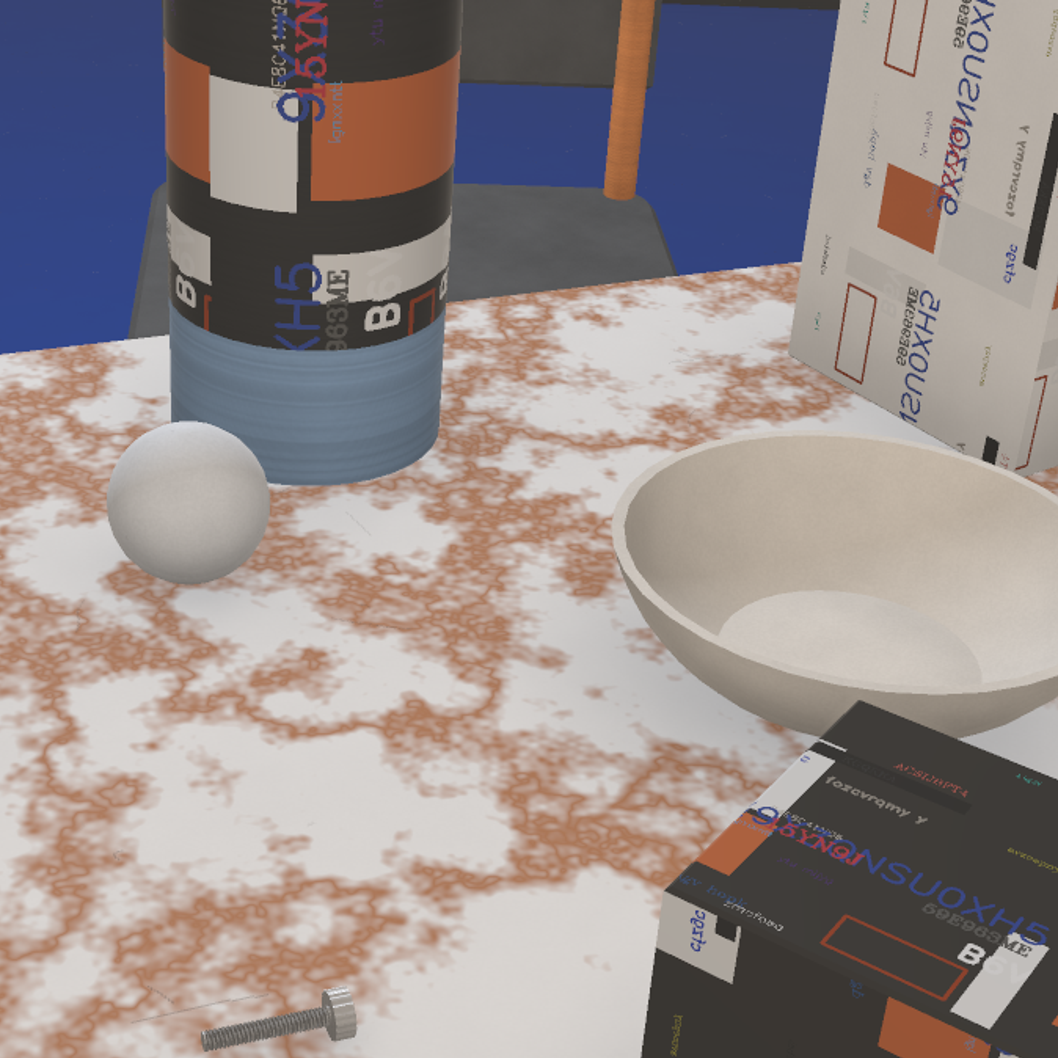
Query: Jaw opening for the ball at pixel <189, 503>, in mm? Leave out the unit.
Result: 38
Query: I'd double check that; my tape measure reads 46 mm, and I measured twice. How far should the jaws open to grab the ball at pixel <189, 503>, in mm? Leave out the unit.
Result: 46
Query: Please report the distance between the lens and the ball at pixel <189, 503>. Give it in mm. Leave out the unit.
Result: 607
